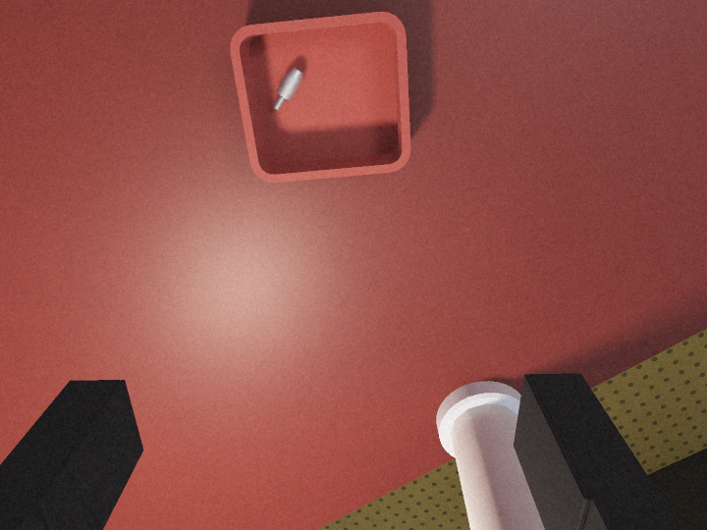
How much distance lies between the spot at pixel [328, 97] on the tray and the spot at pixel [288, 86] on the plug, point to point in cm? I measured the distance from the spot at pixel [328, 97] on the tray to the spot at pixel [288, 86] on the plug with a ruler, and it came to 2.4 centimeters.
2.4
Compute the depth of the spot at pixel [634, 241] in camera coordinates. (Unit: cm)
31.8
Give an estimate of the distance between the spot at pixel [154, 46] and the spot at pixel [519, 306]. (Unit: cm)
27.4
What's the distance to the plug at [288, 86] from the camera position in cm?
26.6
